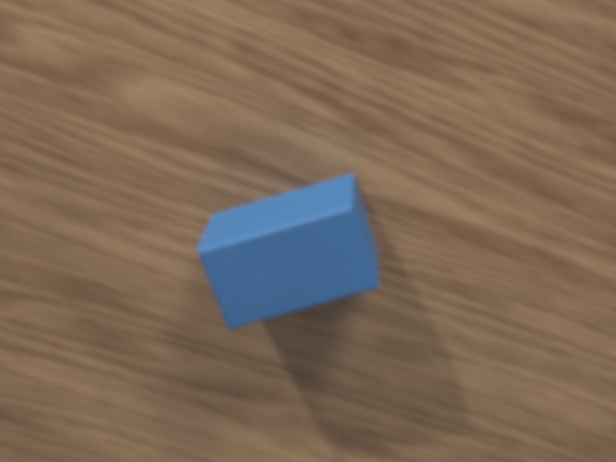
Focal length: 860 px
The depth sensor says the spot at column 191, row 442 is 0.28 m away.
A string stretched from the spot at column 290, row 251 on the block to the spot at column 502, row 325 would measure 0.08 m.
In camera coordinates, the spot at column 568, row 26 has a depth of 0.23 m.
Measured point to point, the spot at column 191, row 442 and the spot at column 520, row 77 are 0.15 m apart.
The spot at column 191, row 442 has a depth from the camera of 0.28 m.
